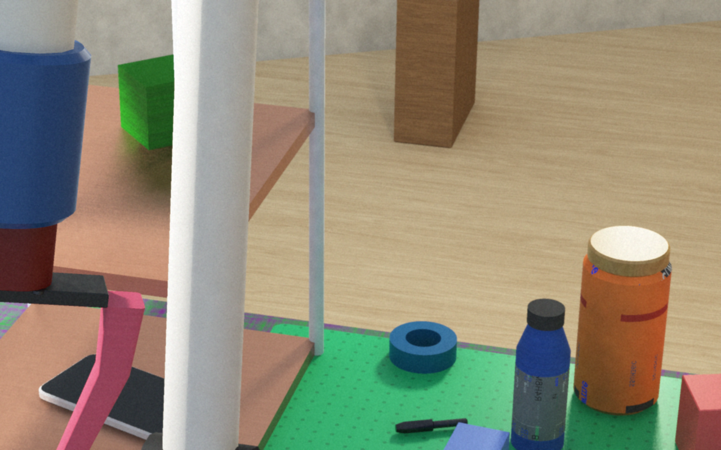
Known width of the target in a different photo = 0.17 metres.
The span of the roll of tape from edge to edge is 0.06 metres.
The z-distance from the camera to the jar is 1.45 metres.
